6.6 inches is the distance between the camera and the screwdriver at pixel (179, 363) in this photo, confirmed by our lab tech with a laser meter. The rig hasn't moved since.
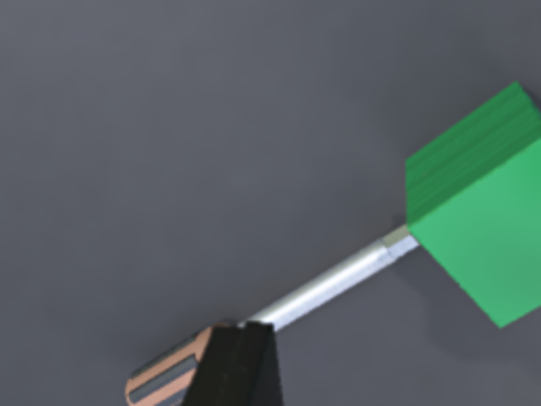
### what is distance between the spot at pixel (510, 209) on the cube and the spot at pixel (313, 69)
2.2 inches

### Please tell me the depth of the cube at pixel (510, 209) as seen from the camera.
4 inches

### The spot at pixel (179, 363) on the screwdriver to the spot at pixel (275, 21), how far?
3.9 inches

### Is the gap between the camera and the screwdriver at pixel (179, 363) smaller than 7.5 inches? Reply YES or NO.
YES

